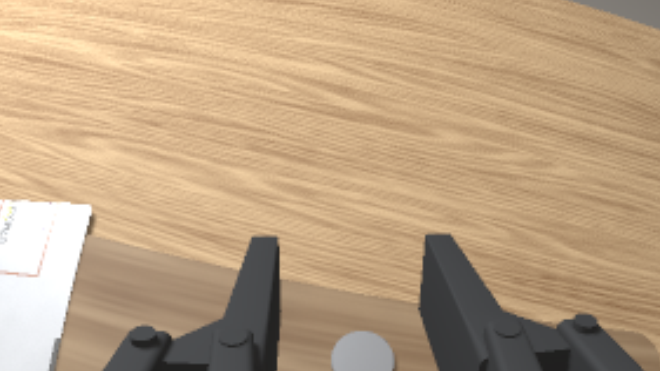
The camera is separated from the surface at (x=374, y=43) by 0.312 m.
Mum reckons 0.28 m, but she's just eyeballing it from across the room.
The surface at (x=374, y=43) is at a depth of 0.312 m.
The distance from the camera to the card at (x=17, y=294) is 0.197 m.
